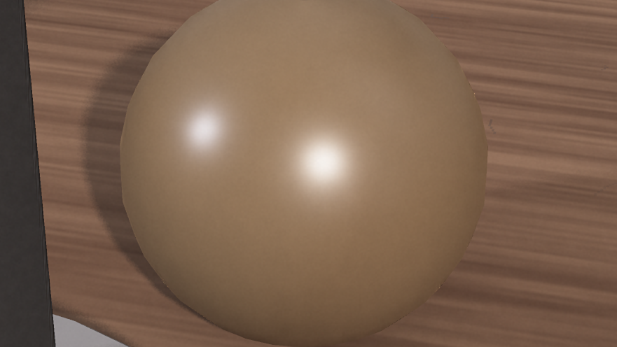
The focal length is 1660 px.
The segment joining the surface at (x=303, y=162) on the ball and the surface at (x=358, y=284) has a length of 0.9 inches.
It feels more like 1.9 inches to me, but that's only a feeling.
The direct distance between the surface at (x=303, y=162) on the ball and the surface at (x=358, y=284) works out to 0.9 inches.
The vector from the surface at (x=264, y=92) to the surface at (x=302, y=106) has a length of 0.3 inches.
